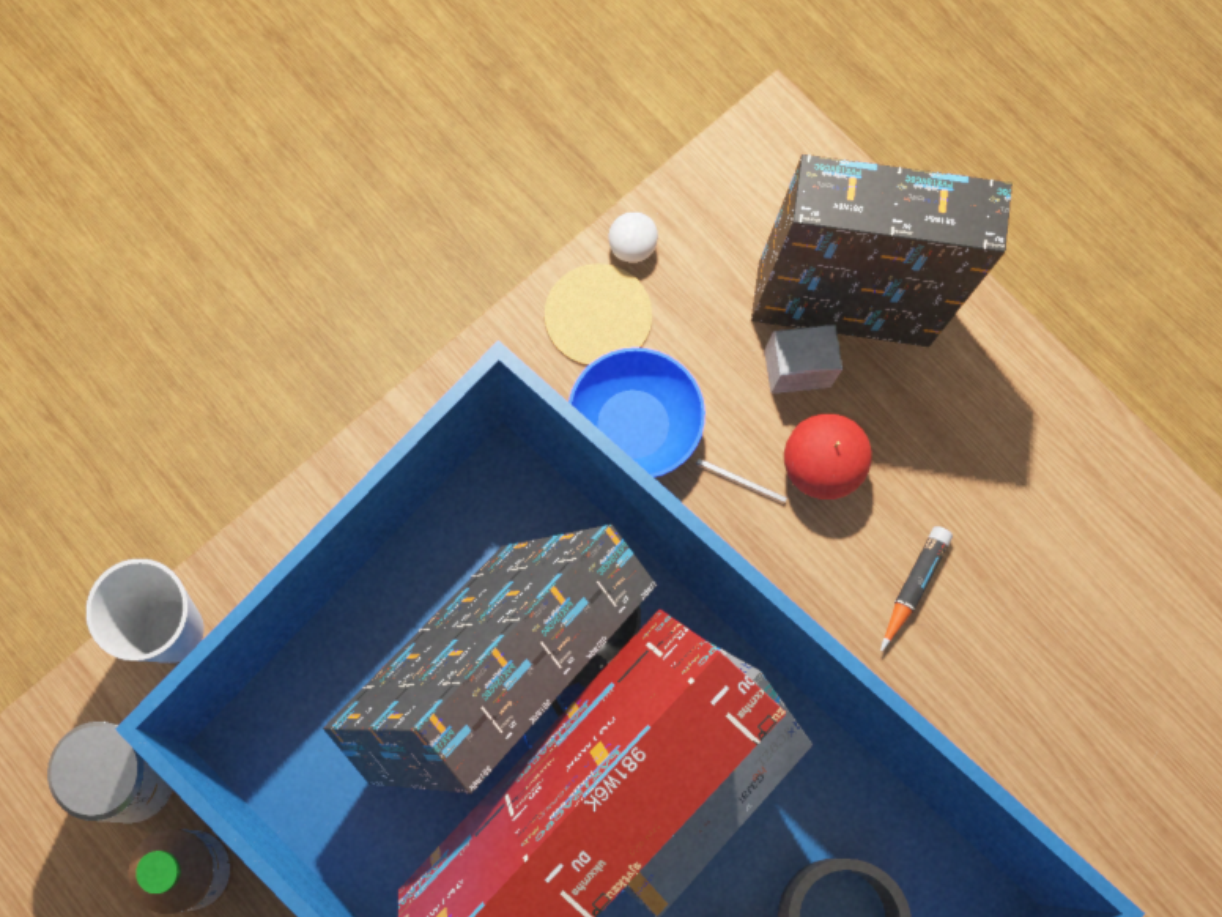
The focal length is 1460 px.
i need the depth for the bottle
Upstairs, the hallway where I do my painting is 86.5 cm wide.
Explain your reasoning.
Actual size ~ 5.8 cm
Endpoints: (181, 831), (181, 911)
Size in the image = 911 - 831 = 80 px
Distance = focal length * actual size / size in the image = 1460 * 5.8 / 80 = 105.8 cm
